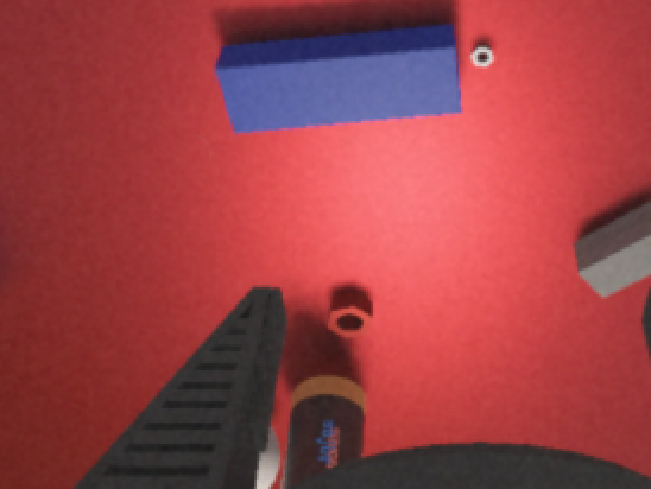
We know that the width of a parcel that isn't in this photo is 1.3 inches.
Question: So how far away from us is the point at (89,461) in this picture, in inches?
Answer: 28 inches

